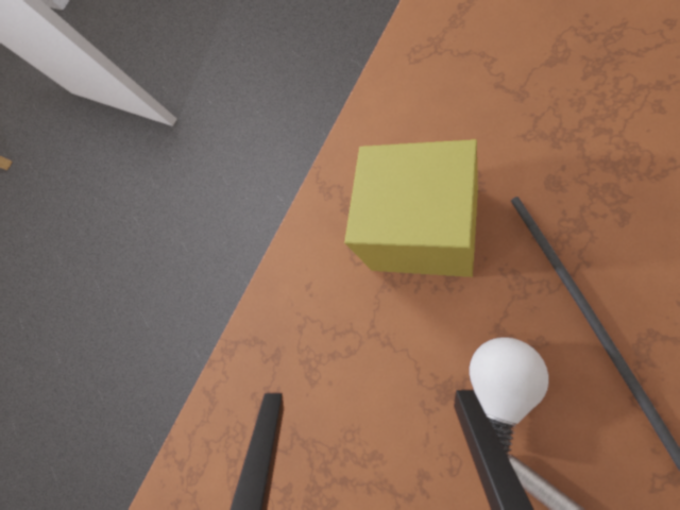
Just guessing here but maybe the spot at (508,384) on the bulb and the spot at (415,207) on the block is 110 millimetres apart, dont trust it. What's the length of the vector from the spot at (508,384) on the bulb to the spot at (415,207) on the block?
Roughly 96 millimetres.
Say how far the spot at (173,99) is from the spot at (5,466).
Roughly 1316 millimetres.
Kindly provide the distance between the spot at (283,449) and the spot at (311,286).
Roughly 107 millimetres.
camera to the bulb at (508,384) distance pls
Roughly 180 millimetres.
